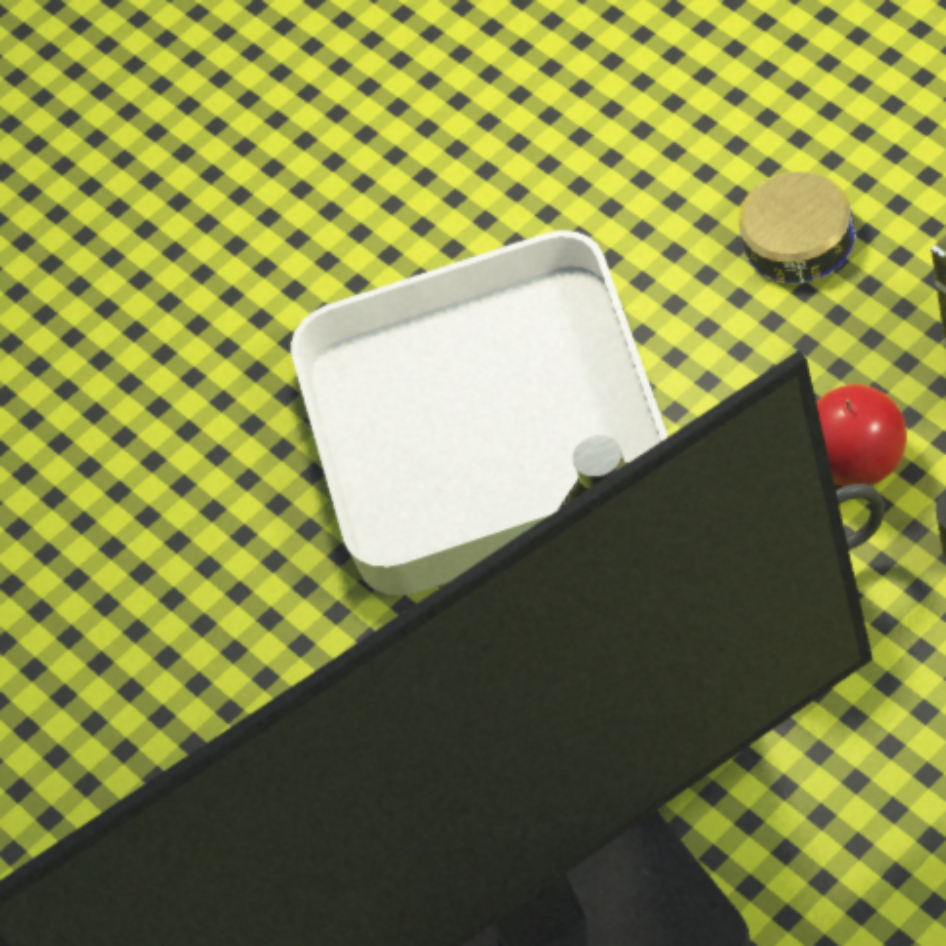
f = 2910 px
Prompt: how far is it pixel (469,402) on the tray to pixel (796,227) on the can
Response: approximately 0.9 ft

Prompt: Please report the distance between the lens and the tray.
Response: approximately 7.1 ft

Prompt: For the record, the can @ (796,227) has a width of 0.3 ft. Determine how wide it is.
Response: 0.3 ft

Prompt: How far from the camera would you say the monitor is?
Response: approximately 6.1 ft

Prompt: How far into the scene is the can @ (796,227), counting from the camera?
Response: approximately 7.7 ft

